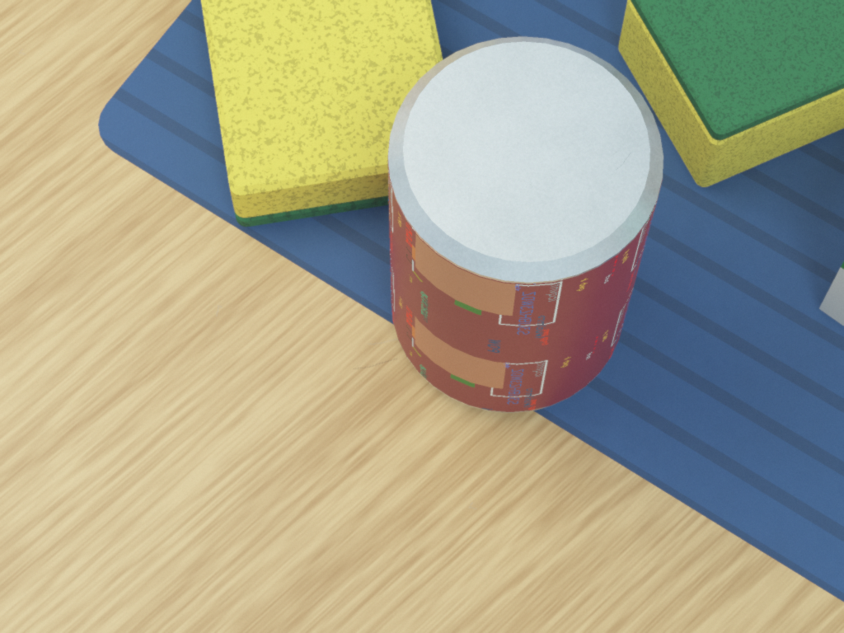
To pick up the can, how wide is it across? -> 7.3 cm
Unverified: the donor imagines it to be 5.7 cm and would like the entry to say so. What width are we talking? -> 7.3 cm
